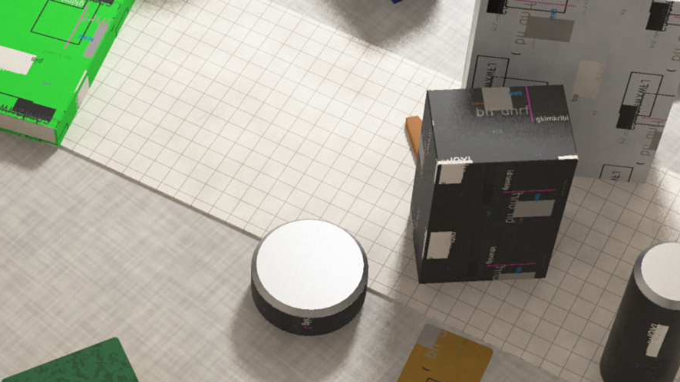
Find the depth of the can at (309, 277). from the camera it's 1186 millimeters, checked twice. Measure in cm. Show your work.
Distance from the camera ≈ 118.6 cm (your figure)
No estimate is needed, so the answer is 118.6 cm.
